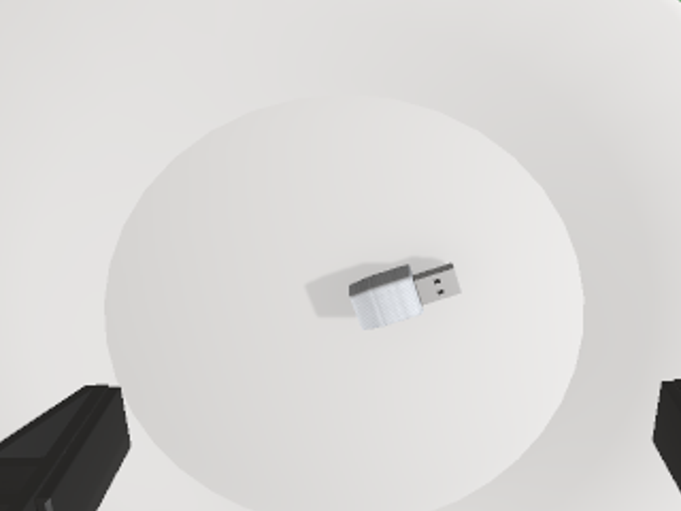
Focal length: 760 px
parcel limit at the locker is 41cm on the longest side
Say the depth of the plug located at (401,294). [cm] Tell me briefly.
Depth: 21.1 centimeters.
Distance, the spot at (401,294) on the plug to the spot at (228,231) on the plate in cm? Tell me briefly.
Roughly 5.2 centimeters in a straight line.
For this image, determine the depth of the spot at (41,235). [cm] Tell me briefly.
Maybe 21.1 centimeters.
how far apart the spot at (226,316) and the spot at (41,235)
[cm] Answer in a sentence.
The distance is about 5.4 centimeters.
